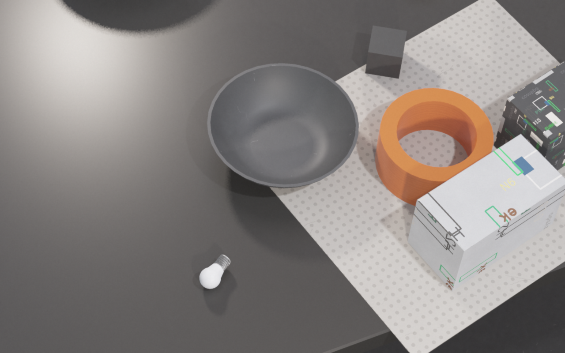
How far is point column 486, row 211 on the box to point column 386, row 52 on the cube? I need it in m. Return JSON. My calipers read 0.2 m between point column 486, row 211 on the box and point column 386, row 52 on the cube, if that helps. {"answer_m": 0.2}
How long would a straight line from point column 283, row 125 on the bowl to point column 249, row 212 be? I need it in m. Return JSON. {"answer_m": 0.1}
